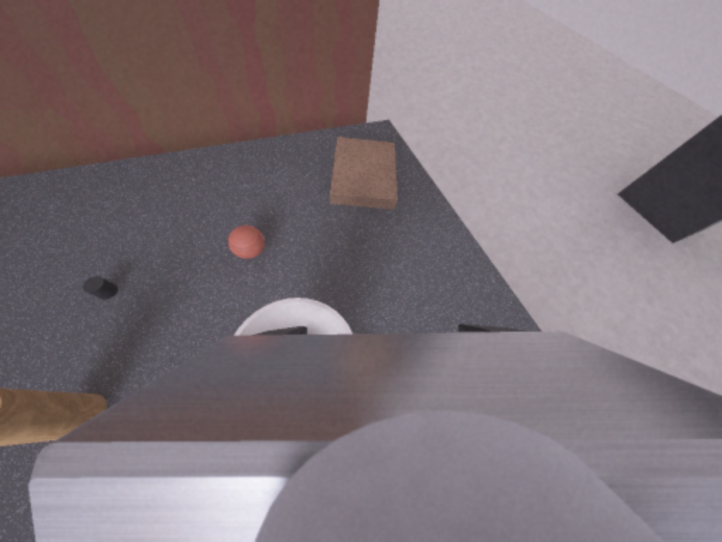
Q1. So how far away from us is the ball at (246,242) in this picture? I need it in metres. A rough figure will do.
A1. The ball at (246,242) is at a depth of 0.28 m.

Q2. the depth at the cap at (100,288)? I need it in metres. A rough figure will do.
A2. Seen from the camera, the cap at (100,288) lies at a depth of 0.26 m.

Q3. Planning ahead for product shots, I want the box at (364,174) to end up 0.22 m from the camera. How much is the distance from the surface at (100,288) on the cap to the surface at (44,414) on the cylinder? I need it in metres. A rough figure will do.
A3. Measured in 3D, the distance from the surface at (100,288) on the cap to the surface at (44,414) on the cylinder is 0.13 m.

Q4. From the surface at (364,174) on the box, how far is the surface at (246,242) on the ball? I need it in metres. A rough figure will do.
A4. The surface at (364,174) on the box and the surface at (246,242) on the ball are 0.2 m apart.

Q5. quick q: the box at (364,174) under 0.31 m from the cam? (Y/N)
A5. N

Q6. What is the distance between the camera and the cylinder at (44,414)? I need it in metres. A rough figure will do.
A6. Measured from the camera, the cylinder at (44,414) is 0.18 m away.

